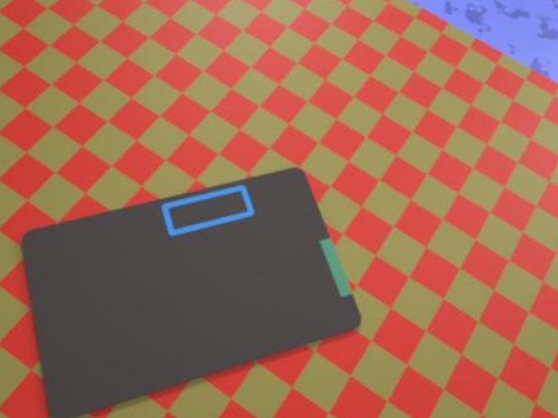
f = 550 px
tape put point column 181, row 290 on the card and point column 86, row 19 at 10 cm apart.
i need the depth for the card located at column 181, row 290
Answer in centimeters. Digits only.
14.6
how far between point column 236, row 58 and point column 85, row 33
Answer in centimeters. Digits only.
5
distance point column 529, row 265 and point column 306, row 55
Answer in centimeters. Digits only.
9.8
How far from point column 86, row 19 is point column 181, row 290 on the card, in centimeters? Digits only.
10
